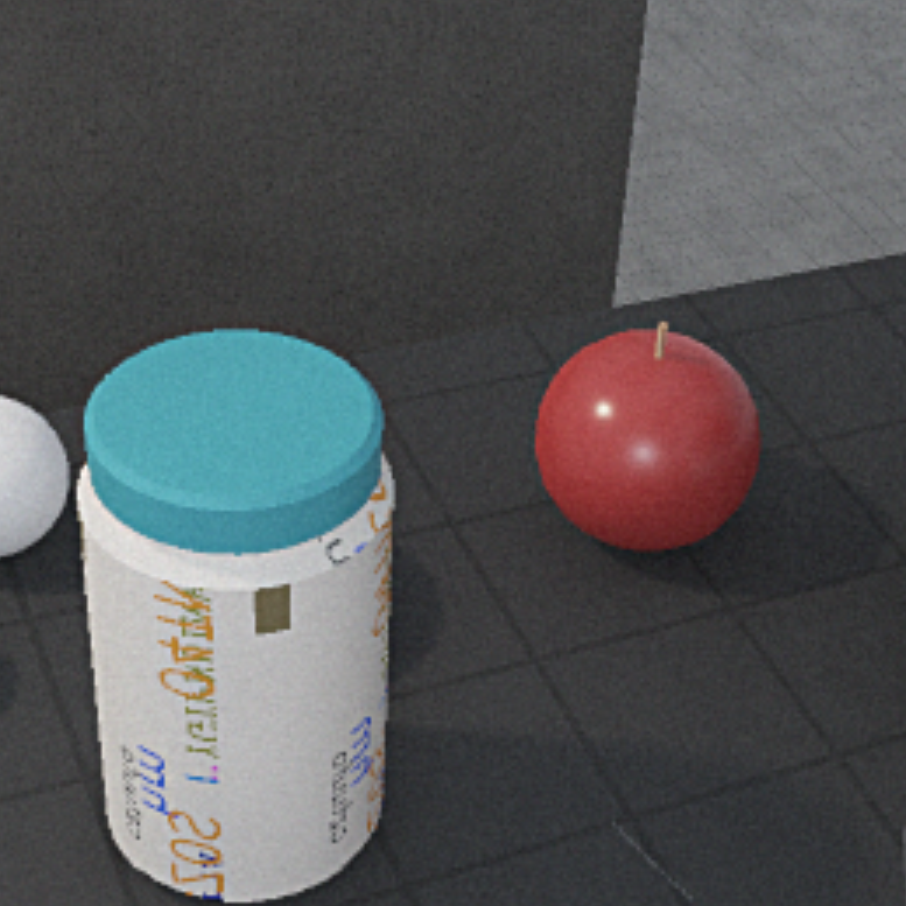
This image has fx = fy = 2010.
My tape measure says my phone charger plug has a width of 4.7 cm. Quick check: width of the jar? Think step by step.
Depth ≈ 41.5 cm
Edges: (89, 615), (386, 615)
Apparent size = 386 - 89 = 297 px
Actual size = depth * apparent size / focal length = 41.5 * 297 / 2010 = 6.1 cm
